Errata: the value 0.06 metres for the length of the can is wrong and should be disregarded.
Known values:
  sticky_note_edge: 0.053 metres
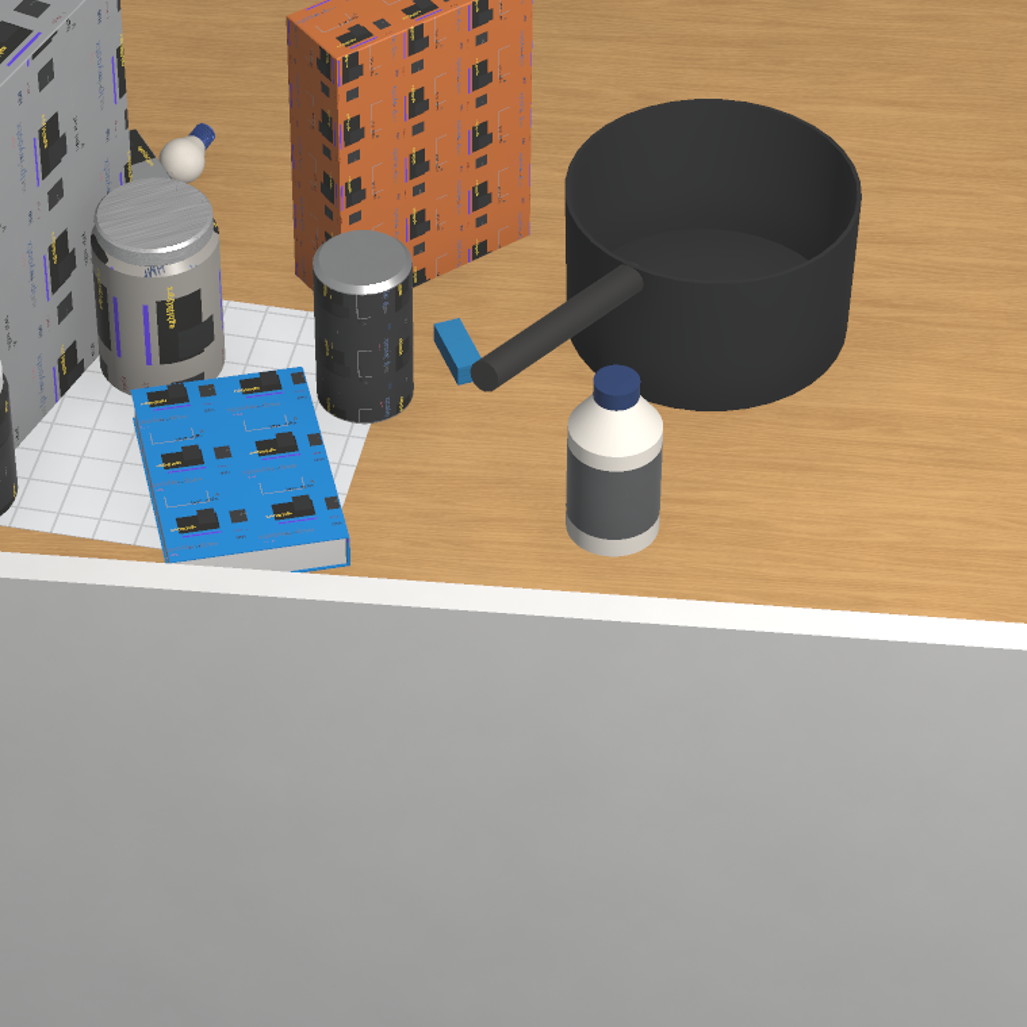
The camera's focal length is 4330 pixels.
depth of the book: 2.86 metres
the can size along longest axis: 0.13 metres
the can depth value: 2.87 metres
